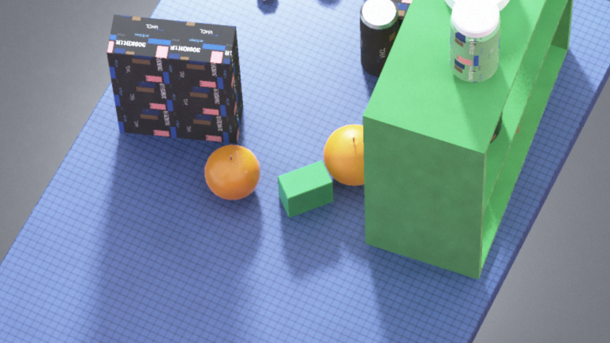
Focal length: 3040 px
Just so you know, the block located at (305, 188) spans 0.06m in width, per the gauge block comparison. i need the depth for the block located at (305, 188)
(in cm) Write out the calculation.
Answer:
True span: about 6.0 cm (as stated)
Opposite edges: (280, 198), (330, 179)
Apparent span = sqrt((330 - 280)^2 + (198 - 179)^2) = 53 px
Depth = focal length * true span / apparent span = 3040 * 6.0 / 53 = 344.2 cm
